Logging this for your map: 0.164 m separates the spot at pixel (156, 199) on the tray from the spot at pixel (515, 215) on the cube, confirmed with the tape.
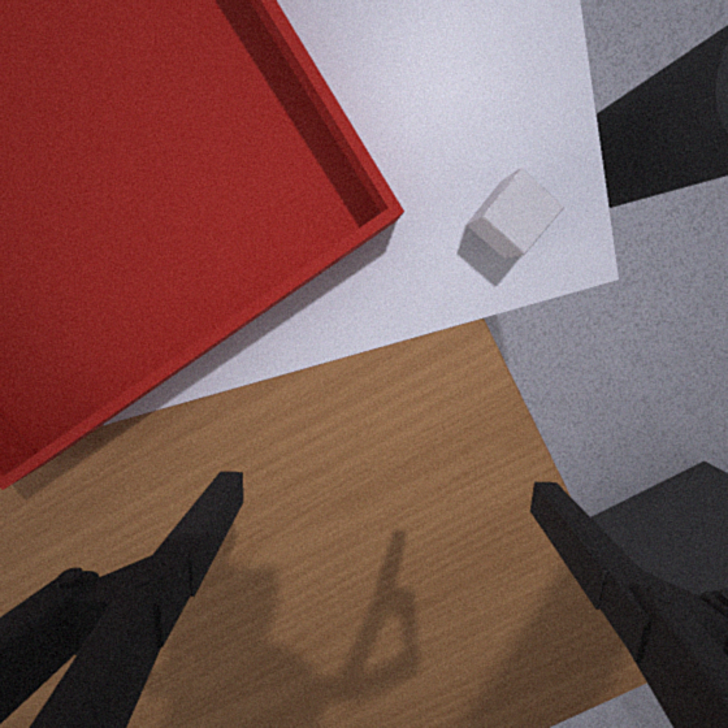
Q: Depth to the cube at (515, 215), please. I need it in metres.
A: approximately 0.171 m
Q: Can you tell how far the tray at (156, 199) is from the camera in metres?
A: approximately 0.186 m
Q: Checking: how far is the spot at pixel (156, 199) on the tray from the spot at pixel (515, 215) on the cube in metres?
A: 0.164 m
